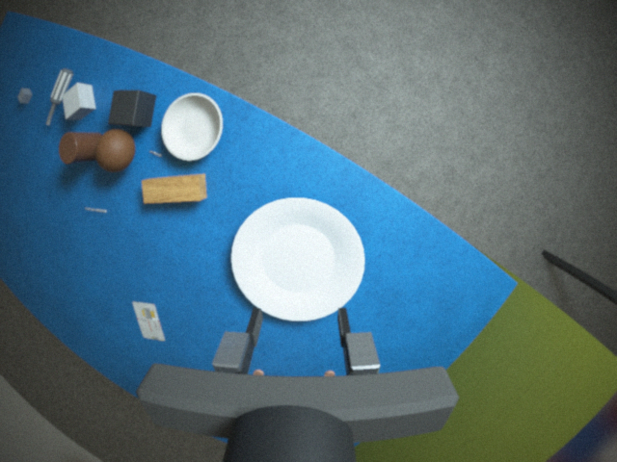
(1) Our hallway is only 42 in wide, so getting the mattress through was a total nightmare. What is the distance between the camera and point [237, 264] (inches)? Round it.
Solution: 16
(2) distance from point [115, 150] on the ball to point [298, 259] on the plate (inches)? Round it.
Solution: 12
